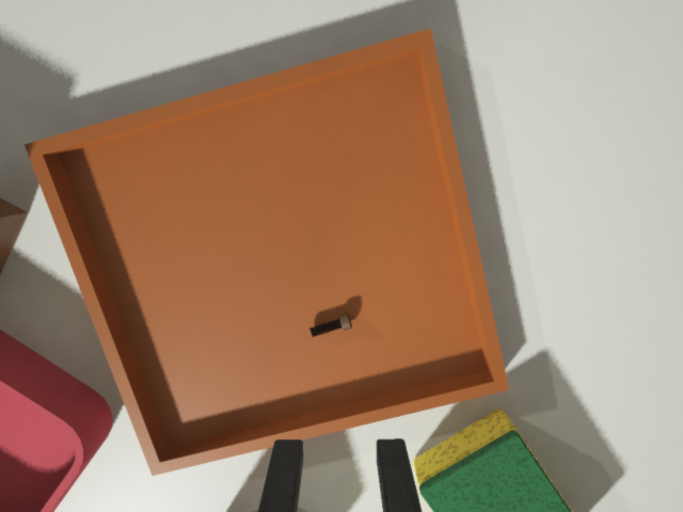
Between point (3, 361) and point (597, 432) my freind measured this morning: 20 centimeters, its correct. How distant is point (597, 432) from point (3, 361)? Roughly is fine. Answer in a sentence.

Measured point to point, point (3, 361) and point (597, 432) are 20 centimeters apart.

